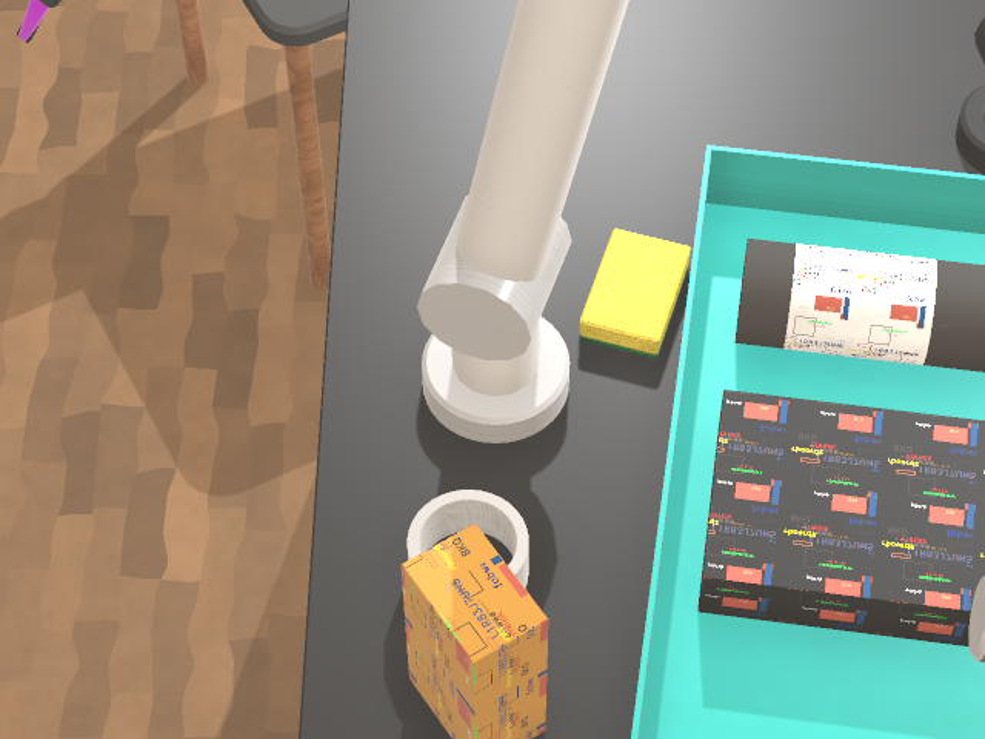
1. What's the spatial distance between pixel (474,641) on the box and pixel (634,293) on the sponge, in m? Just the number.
0.46
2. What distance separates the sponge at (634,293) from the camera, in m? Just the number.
1.96
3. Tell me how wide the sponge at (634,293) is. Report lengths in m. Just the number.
0.07
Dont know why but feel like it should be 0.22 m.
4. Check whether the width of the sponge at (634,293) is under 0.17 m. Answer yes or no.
yes
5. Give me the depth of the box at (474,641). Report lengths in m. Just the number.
1.6
